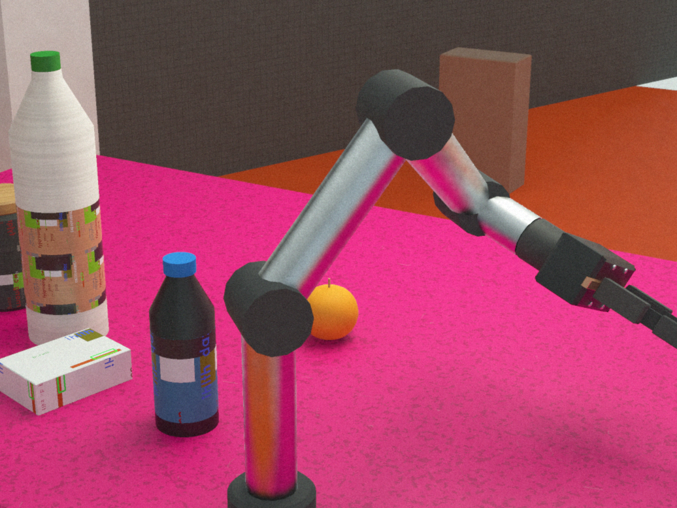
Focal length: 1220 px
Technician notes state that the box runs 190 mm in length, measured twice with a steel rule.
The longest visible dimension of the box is 190 mm.
